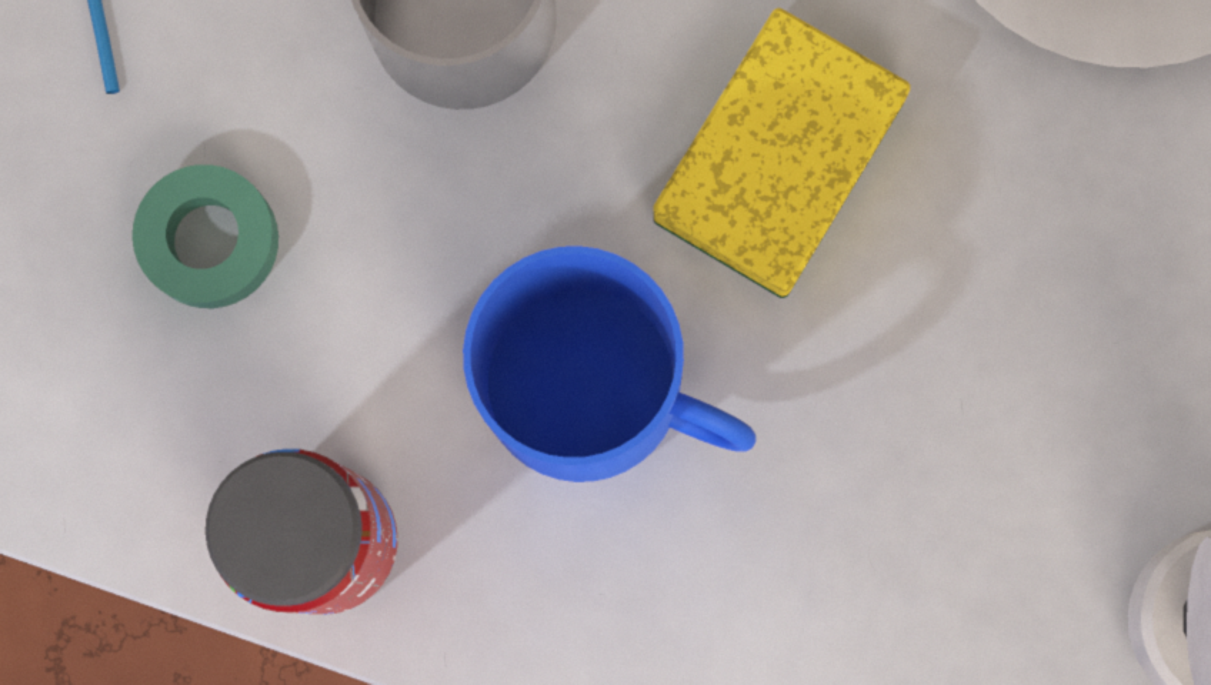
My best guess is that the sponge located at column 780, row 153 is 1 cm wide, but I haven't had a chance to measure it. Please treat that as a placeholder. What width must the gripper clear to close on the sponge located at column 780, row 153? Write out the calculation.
Distance from the camera ≈ 99.7 cm
Edge pixels: (712, 111), (849, 193)
Size in the image = sqrt((849 - 712)^2 + (193 - 111)^2) = 160 px
Focal length ≈ 2300 px
Real size = distance from the camera * size in the image / focal length = 99.7 * 160 / 2300 = 6.9 cm
